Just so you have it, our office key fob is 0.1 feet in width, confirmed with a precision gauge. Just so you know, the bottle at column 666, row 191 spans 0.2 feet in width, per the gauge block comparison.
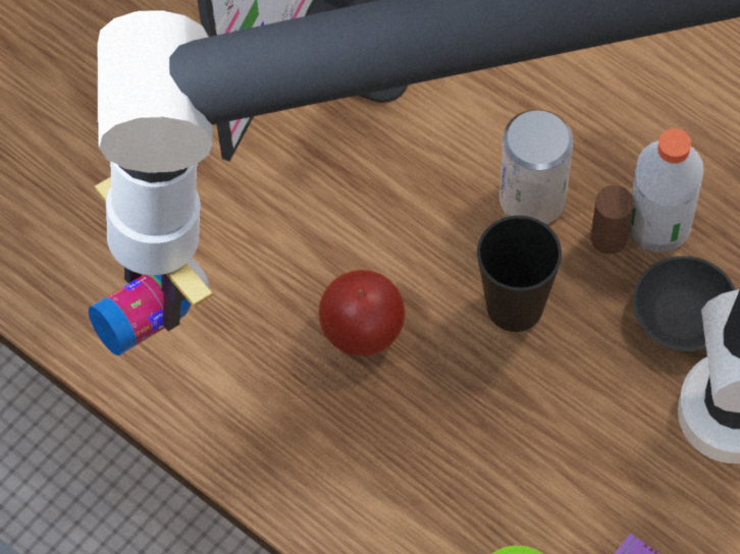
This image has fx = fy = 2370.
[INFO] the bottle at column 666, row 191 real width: 0.2 feet
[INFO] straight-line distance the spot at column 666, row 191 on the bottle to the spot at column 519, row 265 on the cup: 0.5 feet
